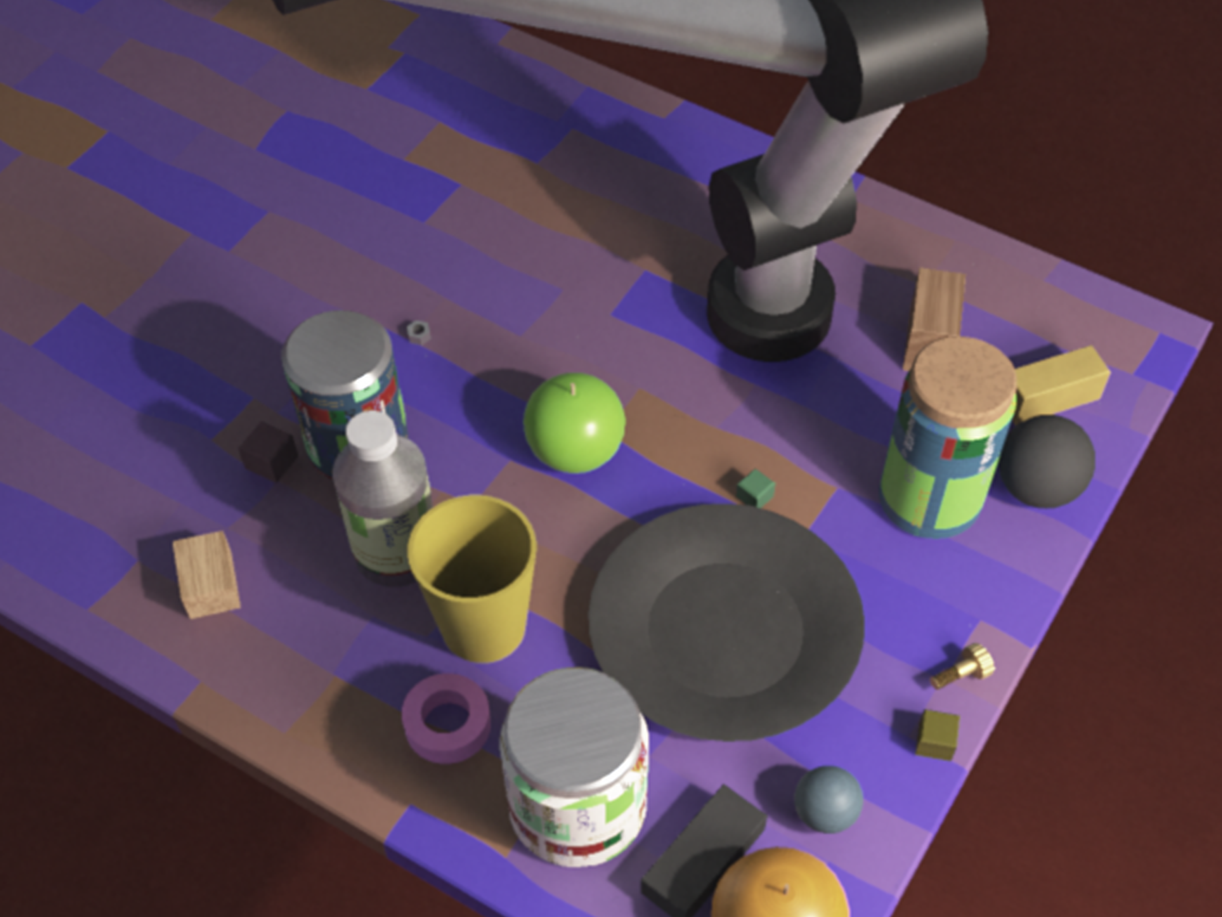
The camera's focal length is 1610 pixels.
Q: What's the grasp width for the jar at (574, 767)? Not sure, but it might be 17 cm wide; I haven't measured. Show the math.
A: Depth ~ 93.5 cm
Edge pixels: (503, 767), (645, 767)
Span in pixels = 645 - 503 = 142 px
Actual span = depth * span in pixels / focal length = 93.5 * 142 / 1610 = 8.2 cm
